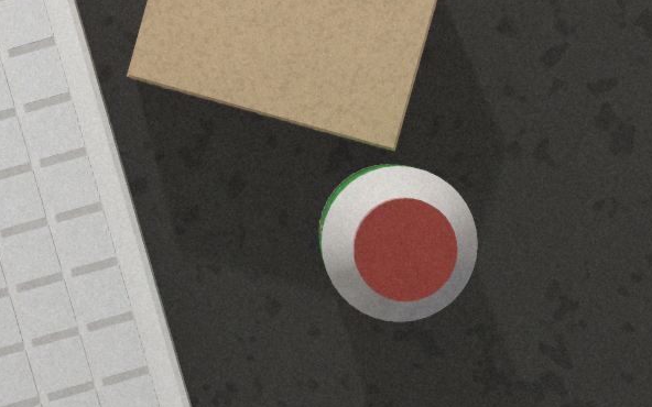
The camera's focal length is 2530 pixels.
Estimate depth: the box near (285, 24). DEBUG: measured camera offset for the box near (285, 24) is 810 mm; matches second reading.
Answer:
810 mm
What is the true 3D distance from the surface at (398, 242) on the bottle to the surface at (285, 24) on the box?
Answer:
110 mm
